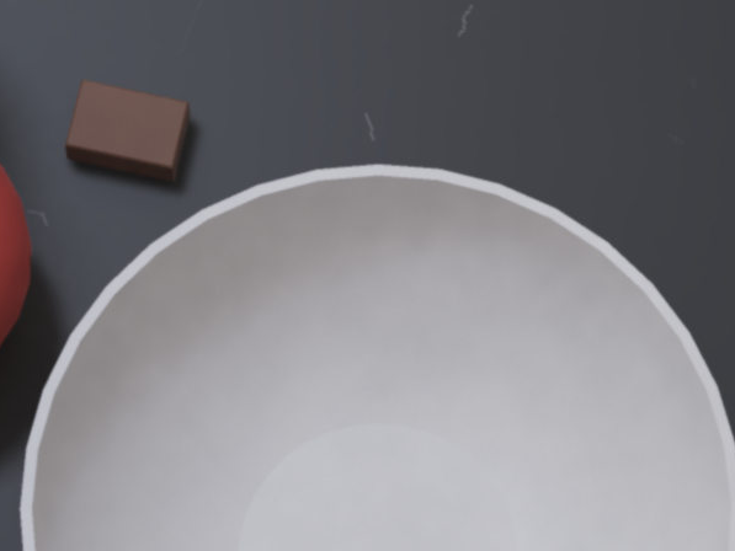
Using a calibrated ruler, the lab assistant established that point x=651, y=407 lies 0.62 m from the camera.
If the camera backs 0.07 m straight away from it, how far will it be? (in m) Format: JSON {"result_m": 0.69}
